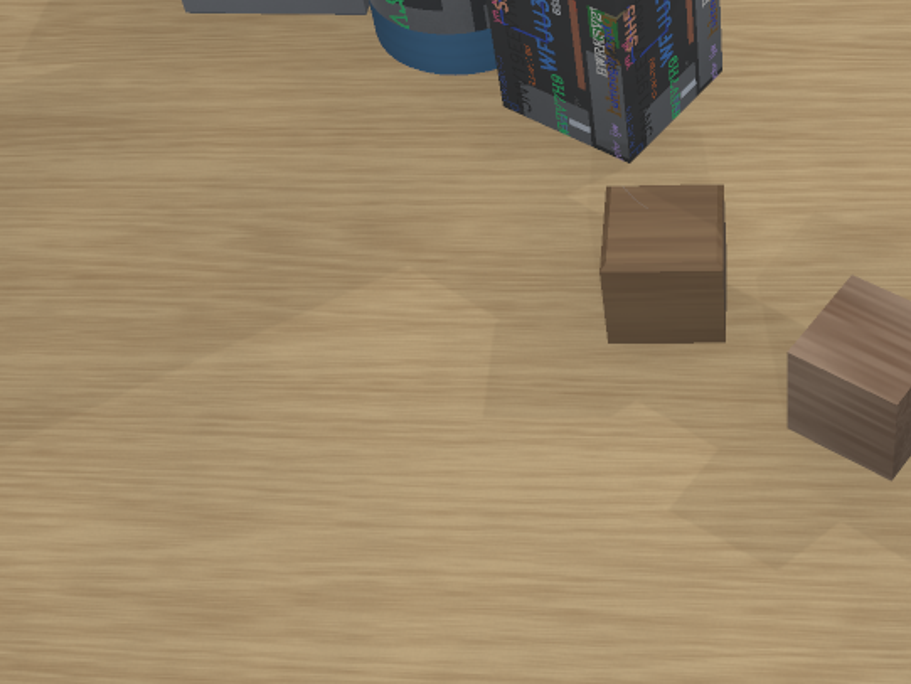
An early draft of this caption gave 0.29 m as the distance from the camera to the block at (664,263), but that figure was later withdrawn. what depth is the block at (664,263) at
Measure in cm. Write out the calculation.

True size ~ 2.9 cm
Opposite edges: (600, 263), (726, 263)
Size in the image = 726 - 600 = 126 px
Focal length ~ 1730 px
Depth = focal length * true size / size in the image = 1730 * 2.9 / 126 = 39.8 cm
